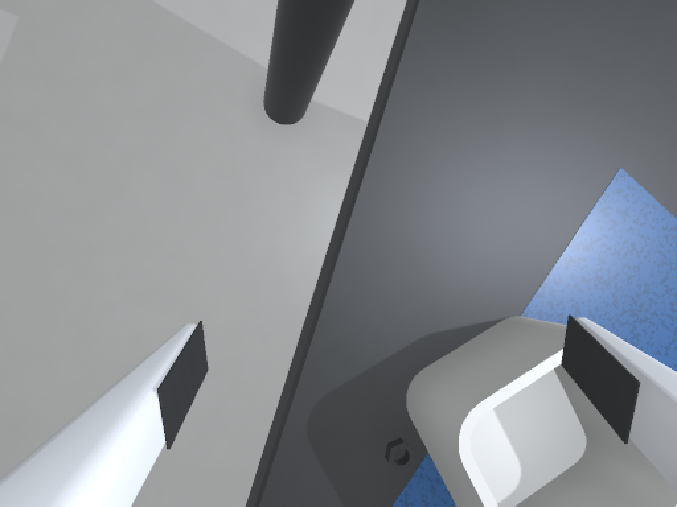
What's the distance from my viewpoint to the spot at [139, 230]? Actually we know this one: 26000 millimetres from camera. Roughly 917 millimetres. The 26000 millimetres figure must have the wrong number or unit.
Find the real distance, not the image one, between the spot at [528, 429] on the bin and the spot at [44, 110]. 978 millimetres
